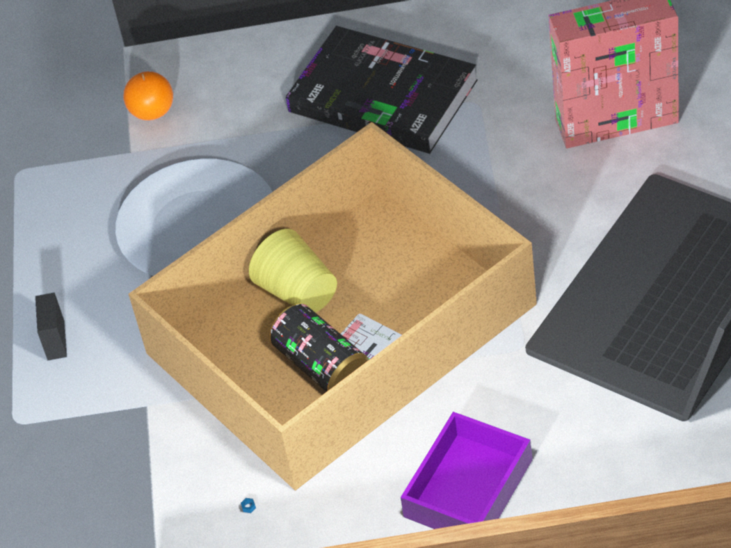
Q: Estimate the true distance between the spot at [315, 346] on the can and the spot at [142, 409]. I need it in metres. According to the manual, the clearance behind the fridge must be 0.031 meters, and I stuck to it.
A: roughly 1.3 meters
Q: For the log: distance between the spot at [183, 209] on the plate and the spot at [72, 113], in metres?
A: roughly 1.5 meters
